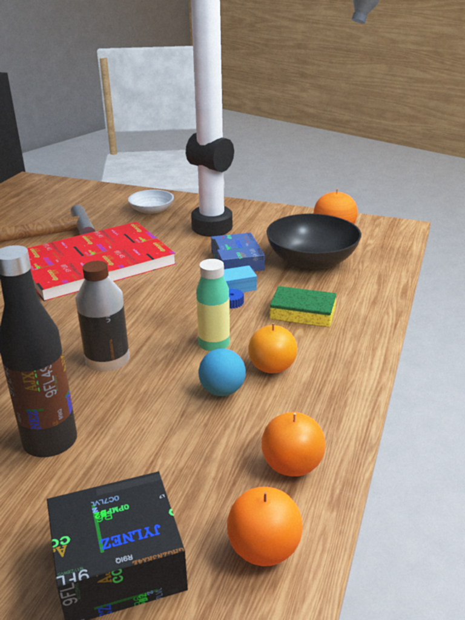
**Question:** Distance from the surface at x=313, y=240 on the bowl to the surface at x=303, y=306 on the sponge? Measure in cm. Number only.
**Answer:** 24.9

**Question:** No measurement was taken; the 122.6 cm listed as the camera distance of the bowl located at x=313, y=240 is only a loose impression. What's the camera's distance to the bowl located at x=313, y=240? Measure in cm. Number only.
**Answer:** 112.9

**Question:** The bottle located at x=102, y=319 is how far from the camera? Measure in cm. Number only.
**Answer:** 79.2

